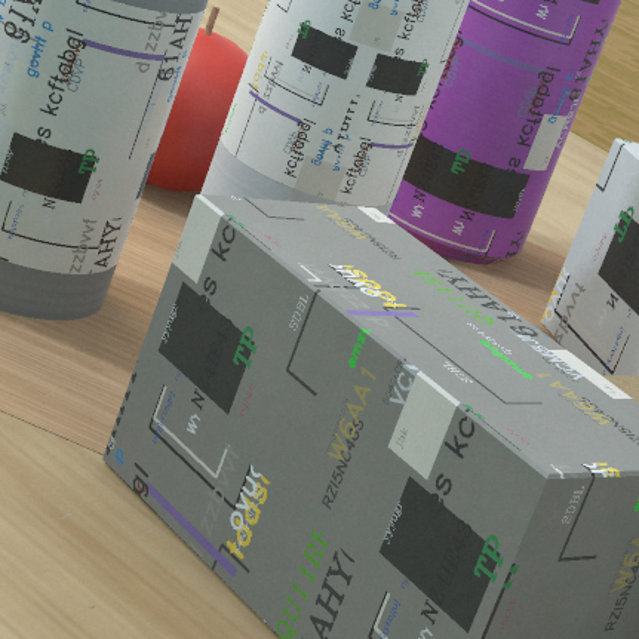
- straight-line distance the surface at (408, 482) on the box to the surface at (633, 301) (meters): 0.267
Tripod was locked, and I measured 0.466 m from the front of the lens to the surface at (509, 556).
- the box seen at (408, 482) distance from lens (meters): 0.489
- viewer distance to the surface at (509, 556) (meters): 0.466
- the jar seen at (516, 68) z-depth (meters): 0.792
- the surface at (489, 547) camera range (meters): 0.47
